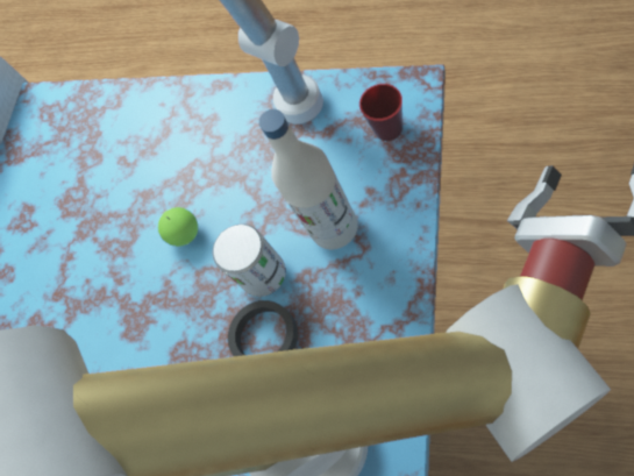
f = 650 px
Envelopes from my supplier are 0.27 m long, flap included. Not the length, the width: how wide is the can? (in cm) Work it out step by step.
Depth ~ 88.1 cm
Endpoints: (231, 279), (267, 242)
Apparent span = sqrt((267 - 231)**2 + (279 - 242)**2) = 52 px
Actual span = depth * apparent span / focal length = 88.1 * 52 / 650 = 7.0 cm
